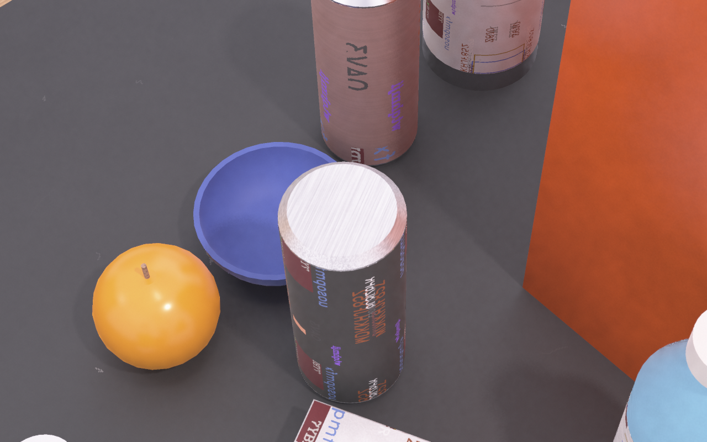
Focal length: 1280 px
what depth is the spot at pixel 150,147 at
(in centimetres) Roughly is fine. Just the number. 71
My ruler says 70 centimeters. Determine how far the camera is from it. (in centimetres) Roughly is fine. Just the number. 70
